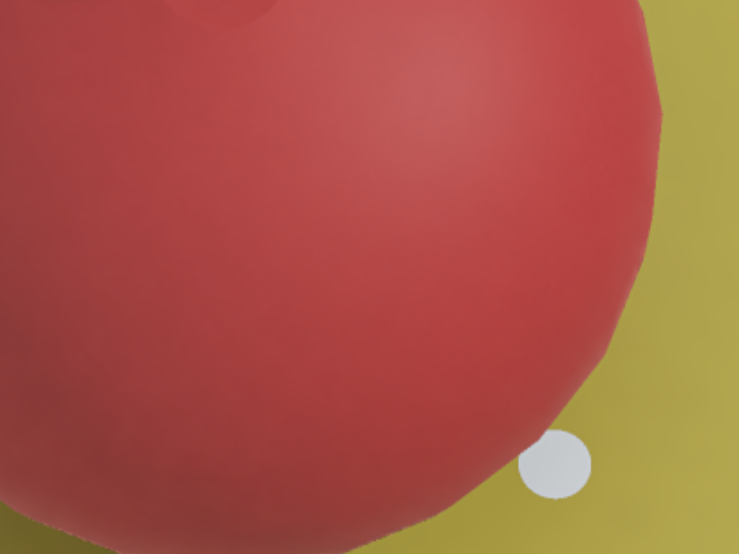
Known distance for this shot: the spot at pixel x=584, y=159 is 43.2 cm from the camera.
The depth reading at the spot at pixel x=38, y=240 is 41.8 cm.
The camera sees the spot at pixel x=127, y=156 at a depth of 41.5 cm.
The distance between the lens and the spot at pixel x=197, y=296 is 41.6 cm.
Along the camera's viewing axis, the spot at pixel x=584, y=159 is 43.2 cm out.
